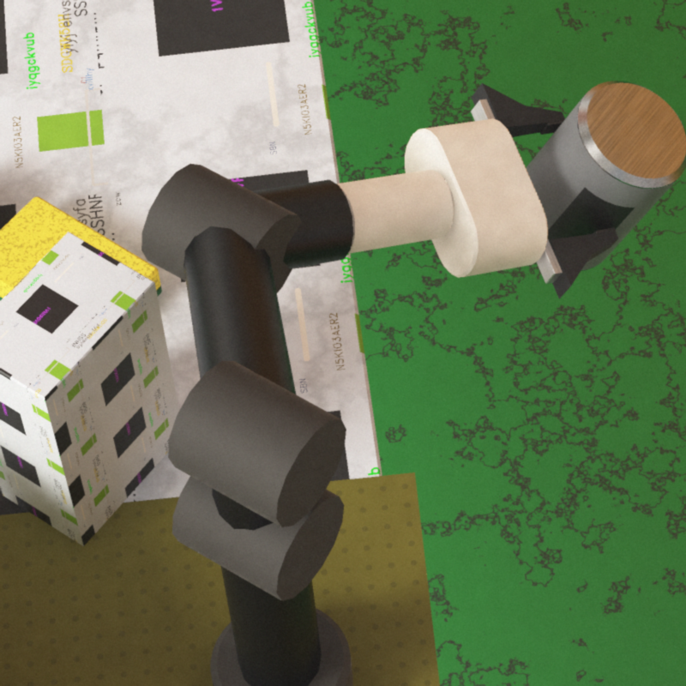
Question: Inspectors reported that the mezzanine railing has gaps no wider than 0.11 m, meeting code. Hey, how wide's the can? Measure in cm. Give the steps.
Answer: Depth ≈ 155.1 cm
Edges: (558, 127), (649, 209)
Size in pixels = √((649 − 558)² + (209 − 127)²) = 122 px
Focal length ≈ 2620 px
Real size = depth × size in pixels ÷ focal length = 155.1 × 122 ÷ 2620 = 7.2 cm
